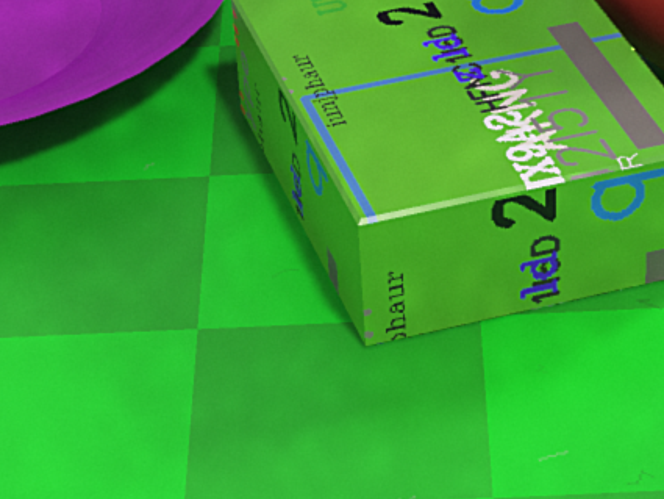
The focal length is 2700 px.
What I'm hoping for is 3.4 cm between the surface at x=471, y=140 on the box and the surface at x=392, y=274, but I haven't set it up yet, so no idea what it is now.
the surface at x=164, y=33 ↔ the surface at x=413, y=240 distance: 10.1 cm
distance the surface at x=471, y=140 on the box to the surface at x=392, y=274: 3.1 cm
